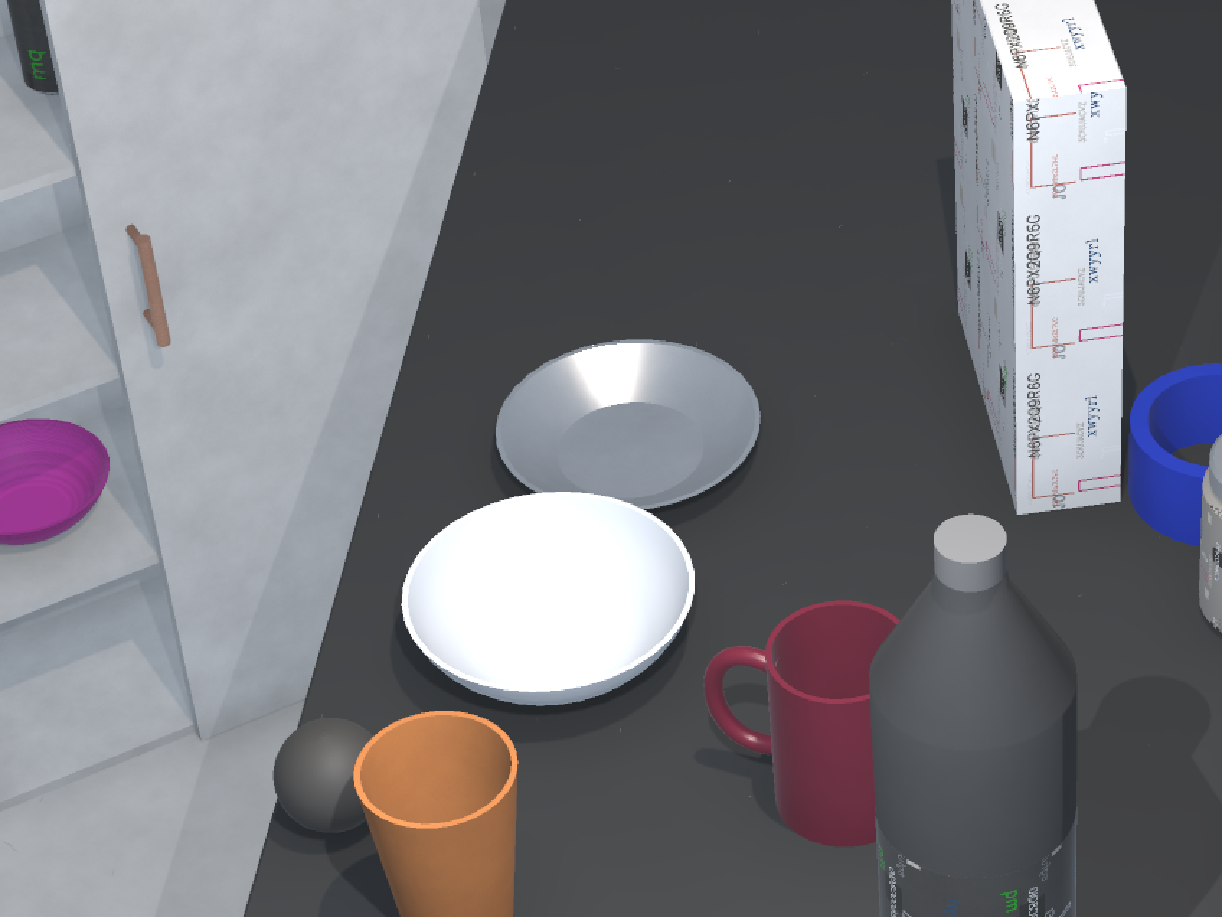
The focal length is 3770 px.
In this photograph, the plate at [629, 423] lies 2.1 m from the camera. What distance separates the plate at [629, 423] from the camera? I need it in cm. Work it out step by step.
Depth ≈ 210.0 cm (from the question)
Answer: 210.0 cm
